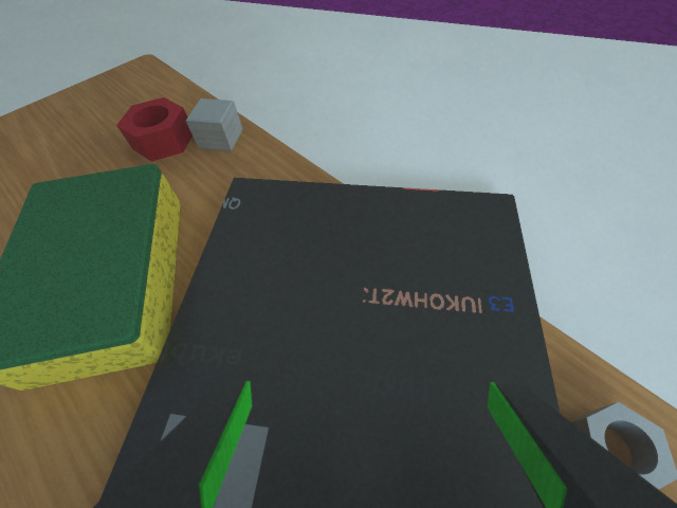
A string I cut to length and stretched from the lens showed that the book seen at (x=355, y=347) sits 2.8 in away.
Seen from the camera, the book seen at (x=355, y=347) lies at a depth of 2.8 in.
